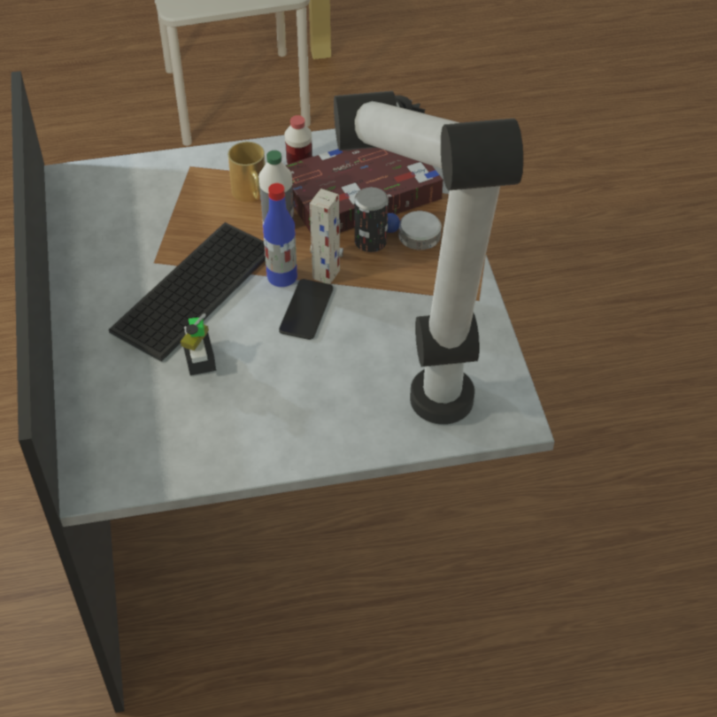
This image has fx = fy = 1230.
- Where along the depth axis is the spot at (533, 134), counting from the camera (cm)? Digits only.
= 388
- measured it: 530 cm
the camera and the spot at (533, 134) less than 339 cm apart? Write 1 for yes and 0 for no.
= 0
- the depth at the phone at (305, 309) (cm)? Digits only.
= 324
